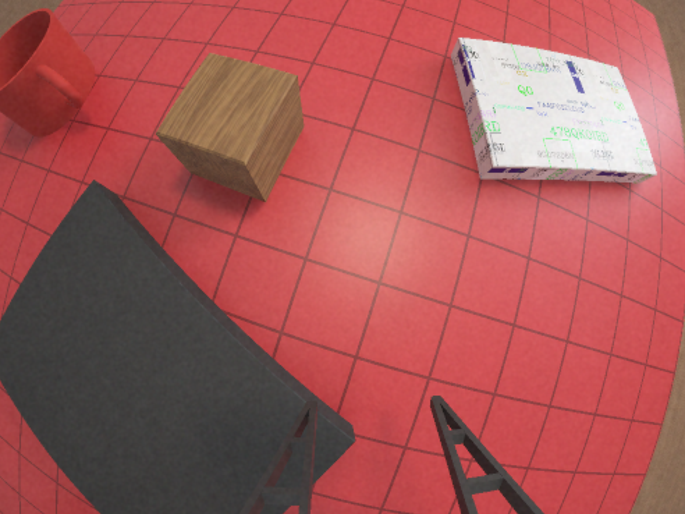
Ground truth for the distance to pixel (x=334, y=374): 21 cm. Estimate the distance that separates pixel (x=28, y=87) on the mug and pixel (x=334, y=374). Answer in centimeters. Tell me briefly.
Straight line: 30.8 centimetres.
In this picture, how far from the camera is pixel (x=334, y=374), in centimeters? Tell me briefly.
That's given as 21 centimetres.
